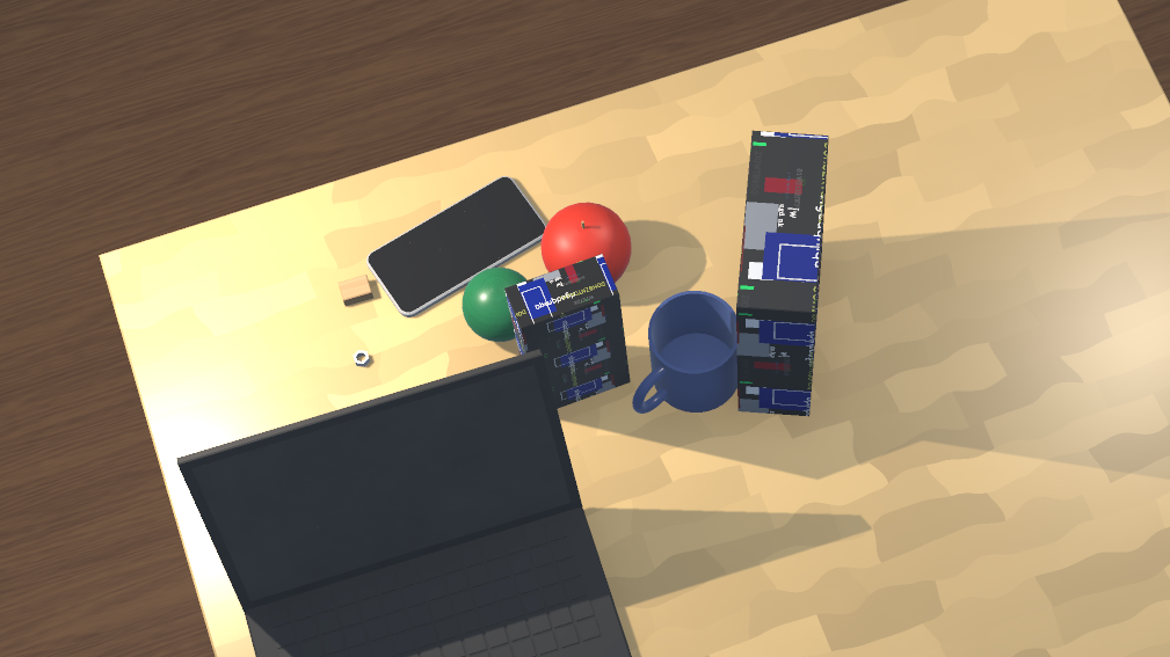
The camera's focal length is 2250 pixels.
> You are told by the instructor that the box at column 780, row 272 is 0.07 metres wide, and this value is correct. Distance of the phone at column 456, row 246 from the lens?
About 2.26 metres
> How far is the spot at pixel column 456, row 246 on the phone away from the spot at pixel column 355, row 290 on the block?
About 0.11 metres
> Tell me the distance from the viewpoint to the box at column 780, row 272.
About 2 metres
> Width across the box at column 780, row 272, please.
0.07 metres
